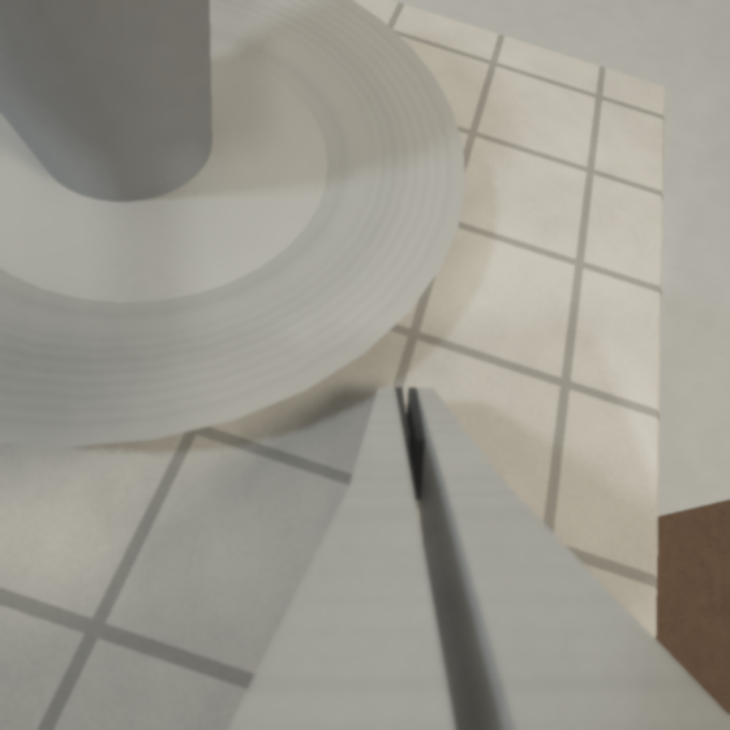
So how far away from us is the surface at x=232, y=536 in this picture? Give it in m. approx. 0.106 m
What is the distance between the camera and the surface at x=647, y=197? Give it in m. approx. 0.169 m
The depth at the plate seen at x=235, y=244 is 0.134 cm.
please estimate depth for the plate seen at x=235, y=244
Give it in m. 0.134 cm can't be right. It looks like about 0.134 m.
